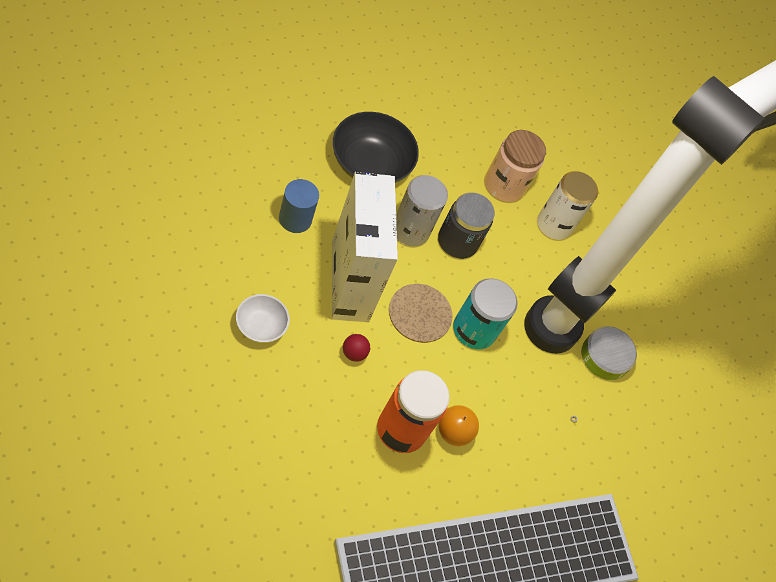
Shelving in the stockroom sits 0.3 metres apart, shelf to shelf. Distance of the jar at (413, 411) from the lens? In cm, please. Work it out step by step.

True size ≈ 7.5 cm
Edge pixels: (390, 398), (436, 425)
Size in pixels = sqrt((436 - 390)^2 + (425 - 398)^2) = 53 px
Focal length ≈ 1020 px
Depth = focal length * true size / size in pixels = 1020 * 7.5 / 53 = 144.3 cm
